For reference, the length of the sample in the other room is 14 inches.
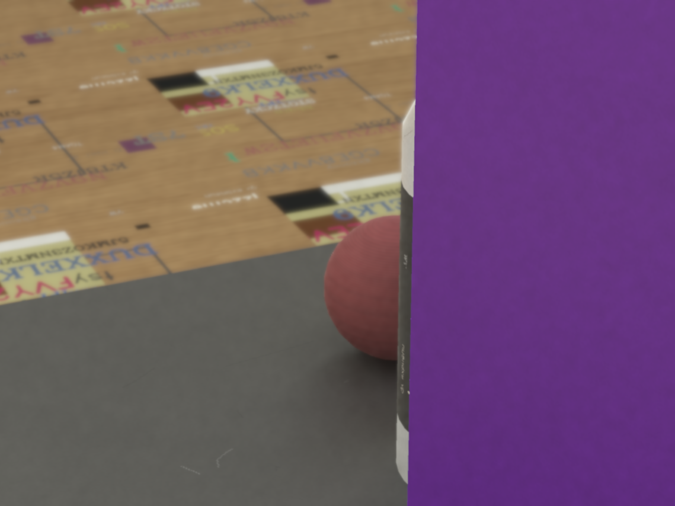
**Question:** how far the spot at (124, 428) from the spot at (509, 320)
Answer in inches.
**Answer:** about 6.9 inches

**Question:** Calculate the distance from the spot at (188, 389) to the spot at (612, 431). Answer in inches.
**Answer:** about 7.7 inches

